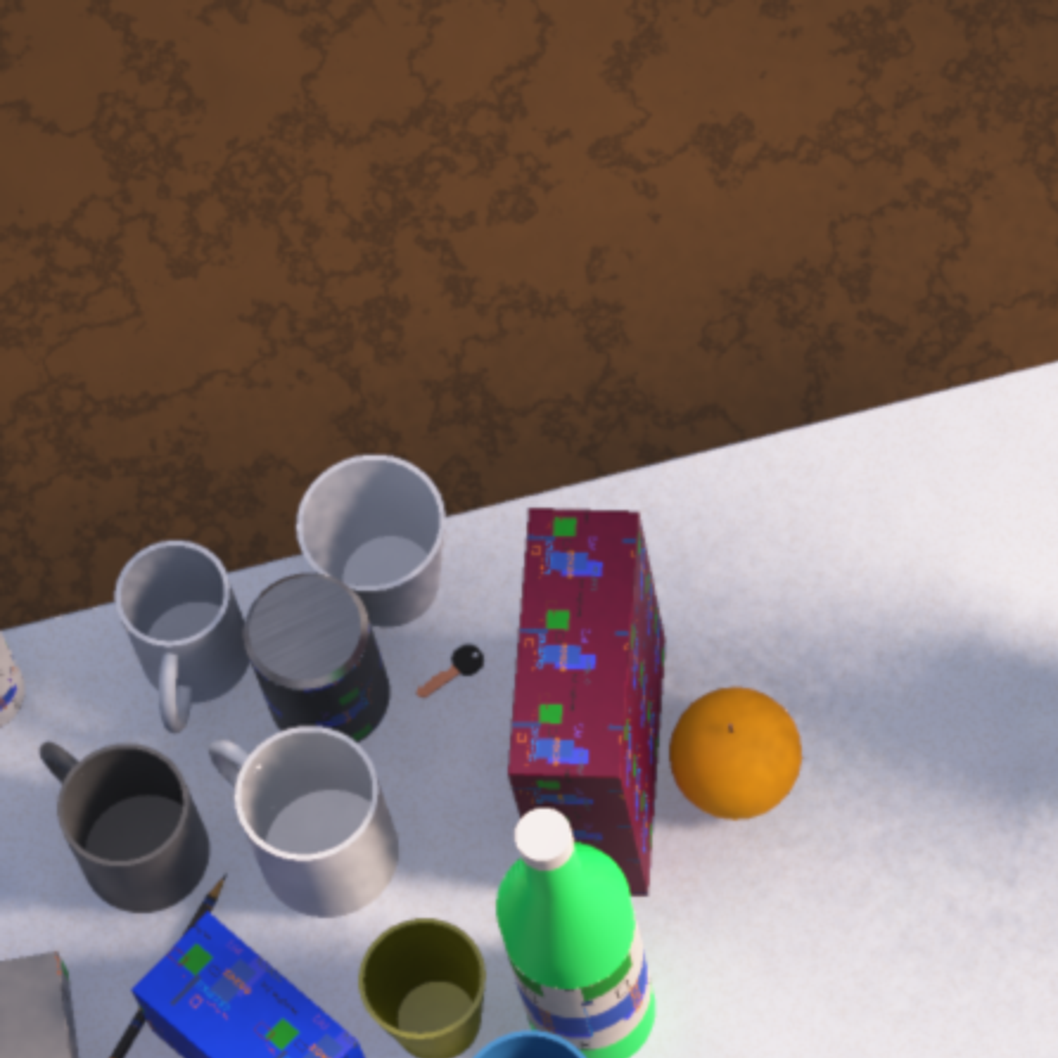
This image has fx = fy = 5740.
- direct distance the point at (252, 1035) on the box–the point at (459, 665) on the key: 29 cm.
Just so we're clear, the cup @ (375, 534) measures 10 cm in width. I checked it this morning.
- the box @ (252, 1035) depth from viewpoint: 339 cm.
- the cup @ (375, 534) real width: 10 cm.
